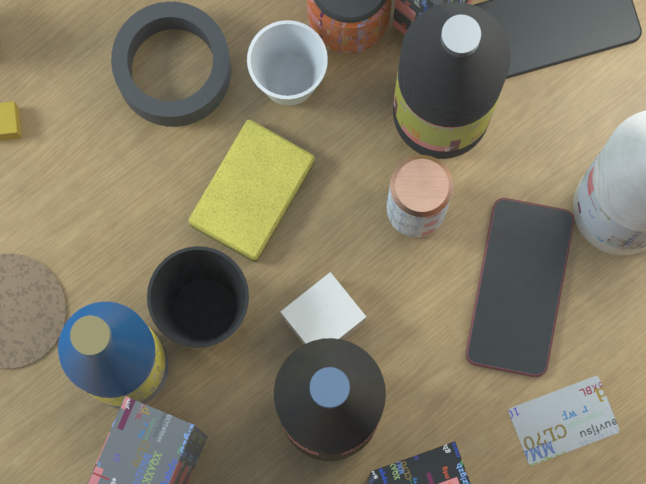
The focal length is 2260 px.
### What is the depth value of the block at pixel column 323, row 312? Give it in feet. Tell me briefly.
Maybe 6.5 feet.

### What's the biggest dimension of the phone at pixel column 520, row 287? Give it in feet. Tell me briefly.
About 0.5 feet.

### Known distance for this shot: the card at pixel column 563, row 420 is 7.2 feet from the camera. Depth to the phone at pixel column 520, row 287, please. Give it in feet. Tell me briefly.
It's 7.2 feet away.

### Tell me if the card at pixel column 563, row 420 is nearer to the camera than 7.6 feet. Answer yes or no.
Yes.

